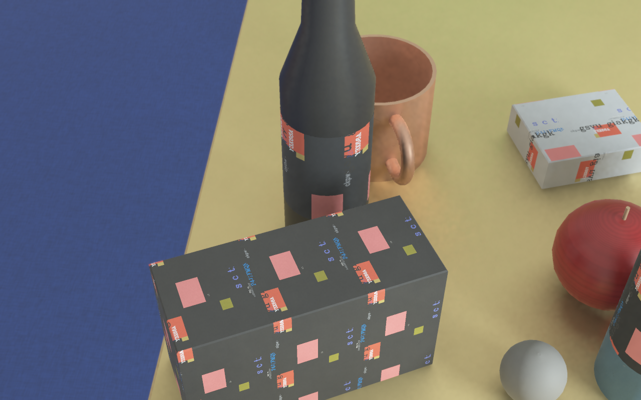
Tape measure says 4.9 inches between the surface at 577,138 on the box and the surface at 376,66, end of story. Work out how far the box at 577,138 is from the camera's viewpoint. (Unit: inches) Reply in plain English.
That's 19.1 inches.
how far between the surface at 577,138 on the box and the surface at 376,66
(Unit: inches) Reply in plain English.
I get 4.9 inches.
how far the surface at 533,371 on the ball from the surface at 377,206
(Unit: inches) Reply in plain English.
3.9 inches
